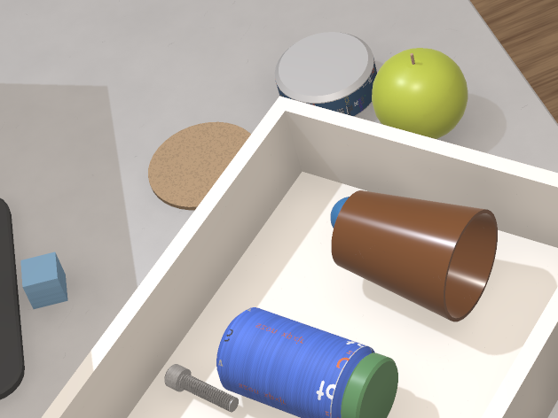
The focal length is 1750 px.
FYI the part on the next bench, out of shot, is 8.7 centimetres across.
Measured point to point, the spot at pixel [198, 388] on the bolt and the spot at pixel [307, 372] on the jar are 10.7 centimetres apart.
